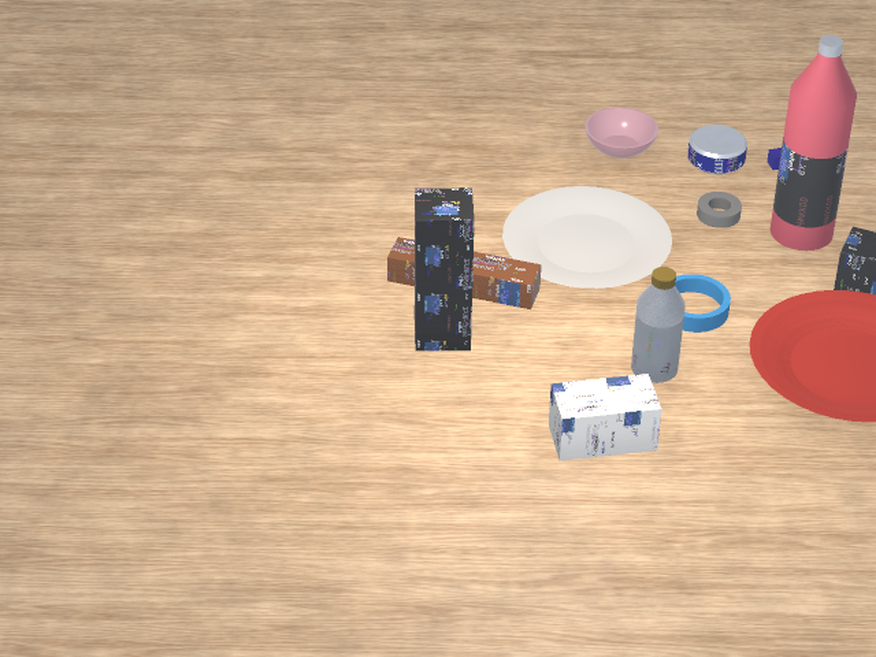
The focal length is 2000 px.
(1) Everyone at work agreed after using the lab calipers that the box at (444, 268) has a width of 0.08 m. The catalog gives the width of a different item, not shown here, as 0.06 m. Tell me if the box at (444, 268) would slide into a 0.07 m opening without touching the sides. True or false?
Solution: False
